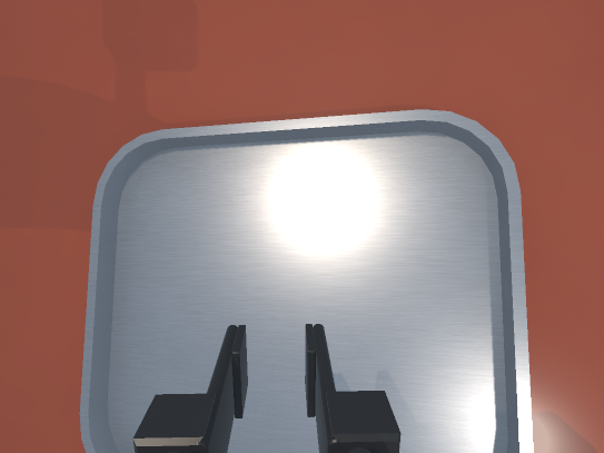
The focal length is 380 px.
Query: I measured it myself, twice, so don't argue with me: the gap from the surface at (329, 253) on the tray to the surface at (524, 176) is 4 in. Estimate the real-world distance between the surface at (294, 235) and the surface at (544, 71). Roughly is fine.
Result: ~6 in
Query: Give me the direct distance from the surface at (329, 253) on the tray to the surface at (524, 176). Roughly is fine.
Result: 4 in
